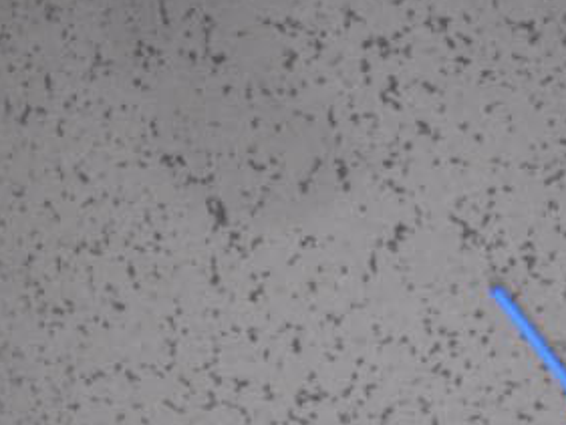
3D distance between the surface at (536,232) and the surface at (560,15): 10.3 cm.
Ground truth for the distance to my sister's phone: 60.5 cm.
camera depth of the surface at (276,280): 22.4 cm.
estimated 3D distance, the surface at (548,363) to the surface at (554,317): 2.2 cm.
